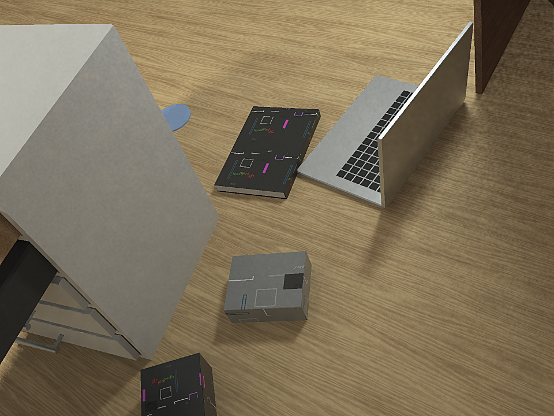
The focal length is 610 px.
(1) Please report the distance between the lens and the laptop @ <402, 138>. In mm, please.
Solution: 1055 mm from the camera.
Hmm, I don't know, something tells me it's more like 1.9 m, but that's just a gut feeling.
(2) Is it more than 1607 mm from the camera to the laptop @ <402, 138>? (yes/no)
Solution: No.
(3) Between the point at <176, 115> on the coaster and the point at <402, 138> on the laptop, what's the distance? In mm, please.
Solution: About 634 mm, straight-line.
